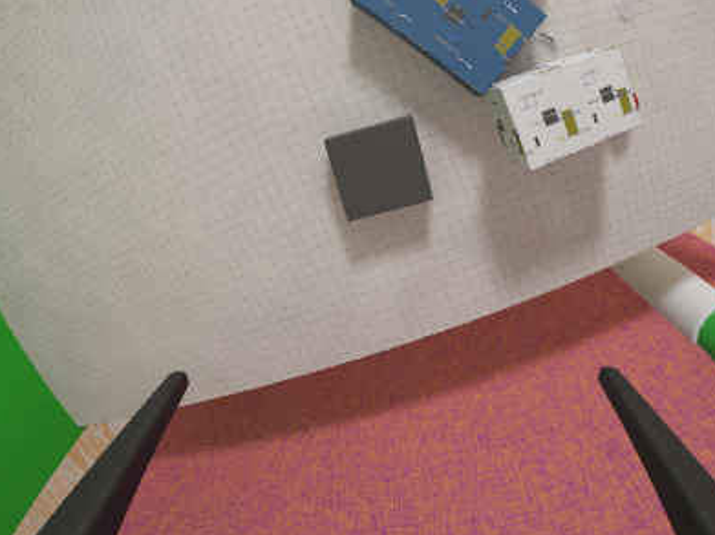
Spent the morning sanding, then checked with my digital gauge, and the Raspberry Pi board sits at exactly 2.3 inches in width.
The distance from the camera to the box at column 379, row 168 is 14 inches.
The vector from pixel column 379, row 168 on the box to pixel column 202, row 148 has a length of 7 inches.
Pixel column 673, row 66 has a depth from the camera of 13 inches.
